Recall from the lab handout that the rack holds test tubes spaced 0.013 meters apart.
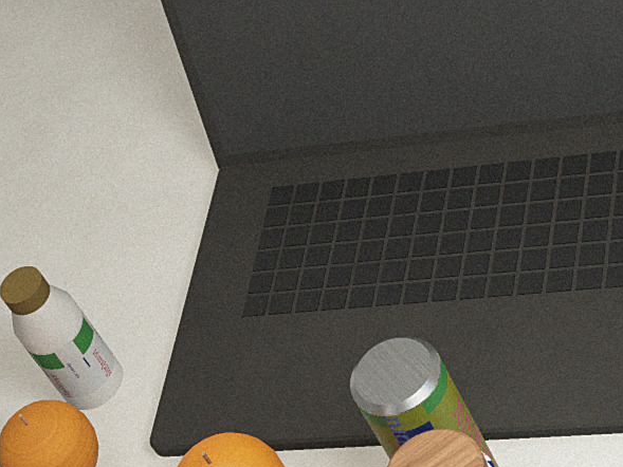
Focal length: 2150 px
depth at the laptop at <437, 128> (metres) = 1.46
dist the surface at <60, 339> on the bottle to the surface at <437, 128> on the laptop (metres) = 0.29
